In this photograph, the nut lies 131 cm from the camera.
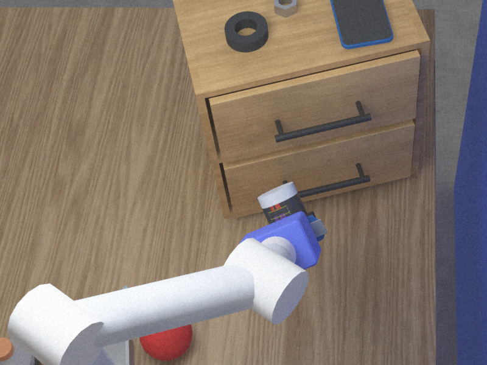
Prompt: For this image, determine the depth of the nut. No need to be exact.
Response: 131 cm.

